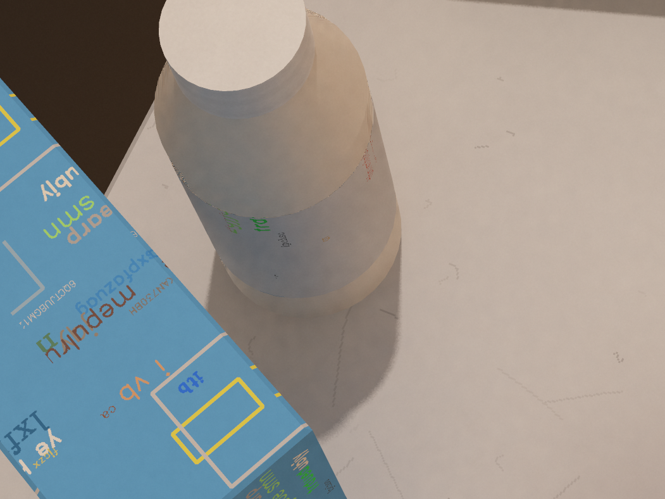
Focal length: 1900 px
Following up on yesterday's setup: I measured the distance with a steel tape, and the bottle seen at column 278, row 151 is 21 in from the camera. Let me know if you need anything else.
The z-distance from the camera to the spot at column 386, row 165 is 23.8 in.
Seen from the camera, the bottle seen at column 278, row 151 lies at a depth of 21 in.
